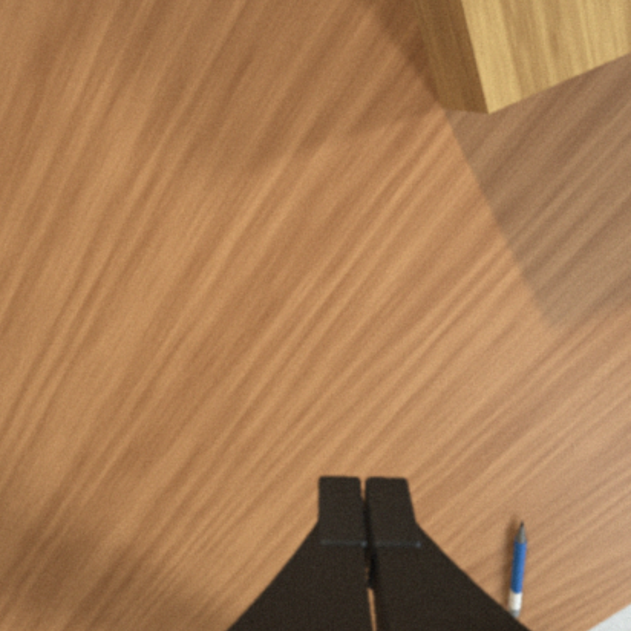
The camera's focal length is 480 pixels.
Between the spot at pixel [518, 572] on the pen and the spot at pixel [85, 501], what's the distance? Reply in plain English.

The distance is about 27.4 centimetres.

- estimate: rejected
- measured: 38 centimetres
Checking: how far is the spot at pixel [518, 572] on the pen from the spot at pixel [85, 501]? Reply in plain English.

Using the given value, 38 centimetres.

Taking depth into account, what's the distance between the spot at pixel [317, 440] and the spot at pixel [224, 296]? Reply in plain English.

Straight line: 13.5 centimetres.

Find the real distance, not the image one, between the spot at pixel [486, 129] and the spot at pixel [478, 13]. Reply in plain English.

I get 10.1 centimetres.

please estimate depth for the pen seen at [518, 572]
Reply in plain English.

The depth is 41.6 centimetres.

